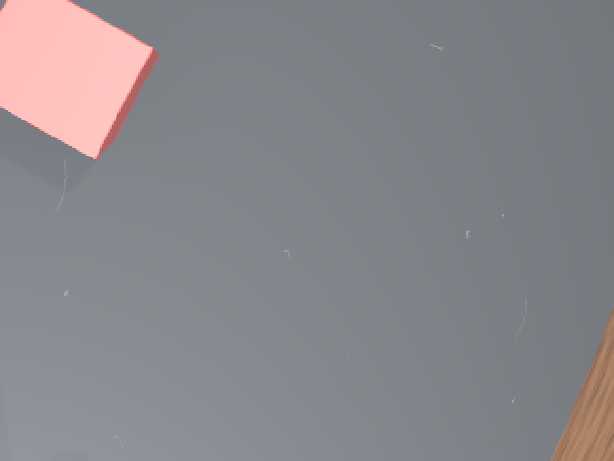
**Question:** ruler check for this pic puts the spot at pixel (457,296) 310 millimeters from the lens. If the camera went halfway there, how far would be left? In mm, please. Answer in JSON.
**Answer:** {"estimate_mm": 155}

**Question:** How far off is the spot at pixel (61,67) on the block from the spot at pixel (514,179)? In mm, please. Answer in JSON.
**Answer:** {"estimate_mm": 200}

